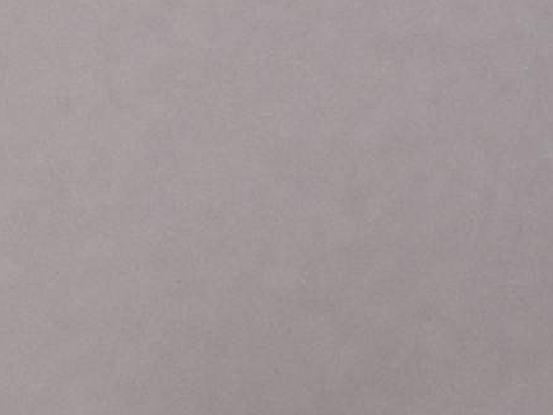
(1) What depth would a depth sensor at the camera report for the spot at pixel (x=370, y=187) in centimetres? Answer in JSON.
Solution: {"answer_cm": 43.4}
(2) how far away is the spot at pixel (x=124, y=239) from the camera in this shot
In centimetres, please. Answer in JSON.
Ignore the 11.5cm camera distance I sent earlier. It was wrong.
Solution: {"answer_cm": 45}
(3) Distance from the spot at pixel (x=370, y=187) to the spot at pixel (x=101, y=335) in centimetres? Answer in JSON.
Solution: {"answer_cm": 7.8}
